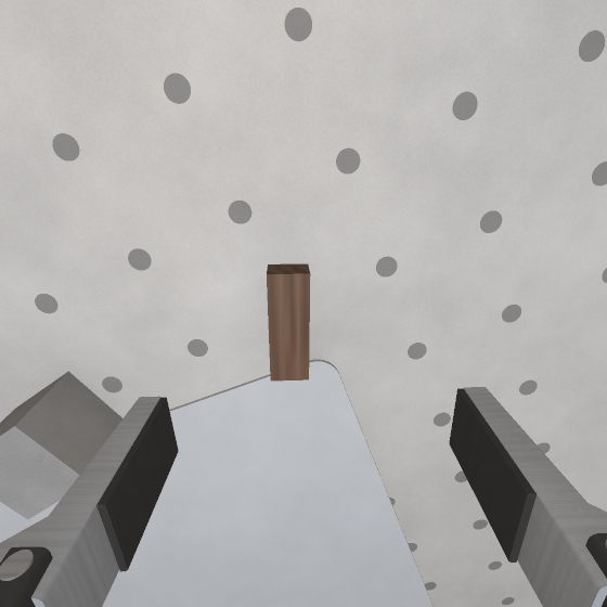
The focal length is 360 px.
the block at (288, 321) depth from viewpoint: 16 centimetres
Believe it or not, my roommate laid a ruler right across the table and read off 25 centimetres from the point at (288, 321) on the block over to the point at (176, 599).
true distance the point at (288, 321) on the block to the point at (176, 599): 25 centimetres
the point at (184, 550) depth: 24 centimetres
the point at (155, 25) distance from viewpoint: 13 centimetres
